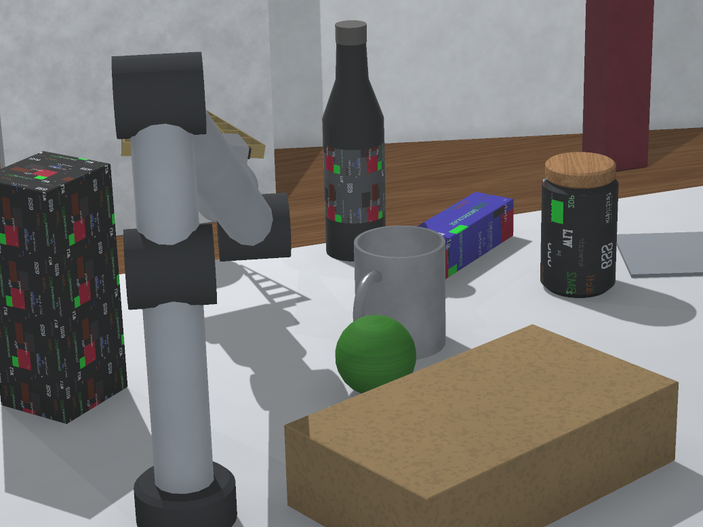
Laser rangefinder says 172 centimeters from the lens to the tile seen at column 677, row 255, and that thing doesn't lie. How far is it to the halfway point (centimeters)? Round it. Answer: Going by the figure you gave, it's 86 centimeters.
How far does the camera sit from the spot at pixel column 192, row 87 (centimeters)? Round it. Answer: The depth is 116 centimeters.
